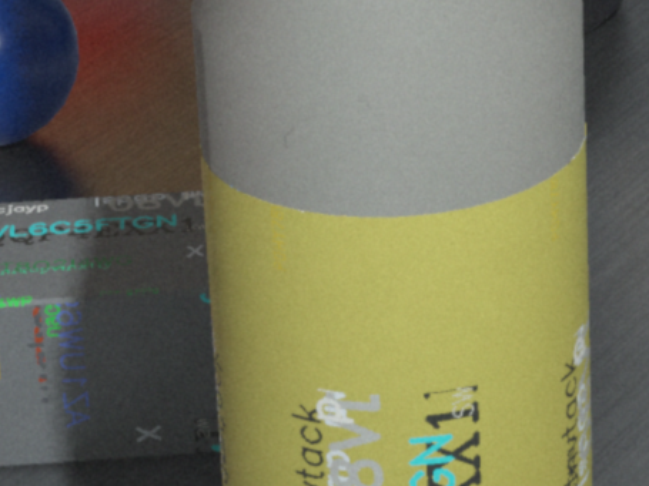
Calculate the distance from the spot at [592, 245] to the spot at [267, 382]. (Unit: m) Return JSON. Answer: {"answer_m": 0.236}
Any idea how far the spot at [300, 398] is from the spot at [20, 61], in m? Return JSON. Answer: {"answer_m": 0.281}
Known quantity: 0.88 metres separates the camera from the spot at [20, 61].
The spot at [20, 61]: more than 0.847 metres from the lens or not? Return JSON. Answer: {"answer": true}
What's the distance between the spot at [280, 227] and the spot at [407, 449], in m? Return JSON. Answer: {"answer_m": 0.043}
